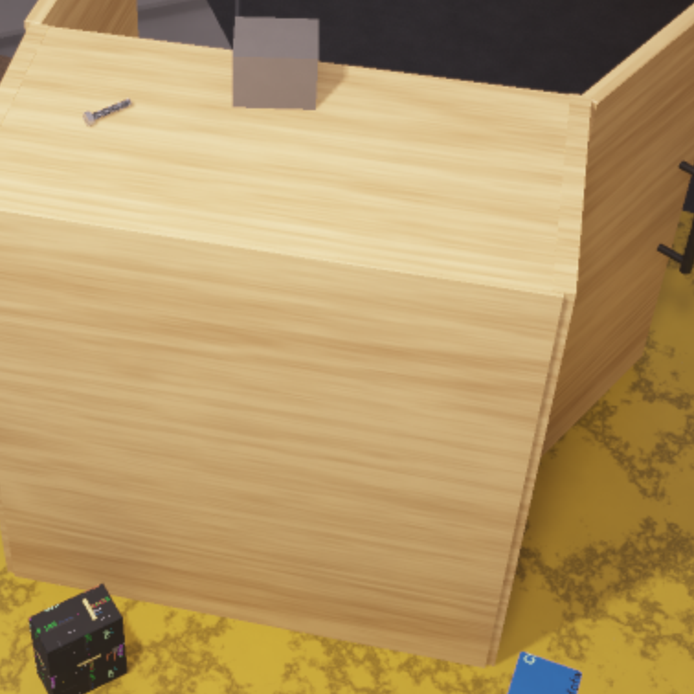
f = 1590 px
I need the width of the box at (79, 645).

7.6 cm

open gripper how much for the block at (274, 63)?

6.1 cm

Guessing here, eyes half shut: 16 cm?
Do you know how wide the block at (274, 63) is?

6.1 cm

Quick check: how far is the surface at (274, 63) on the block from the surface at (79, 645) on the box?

50.8 cm

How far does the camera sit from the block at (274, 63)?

115.4 cm

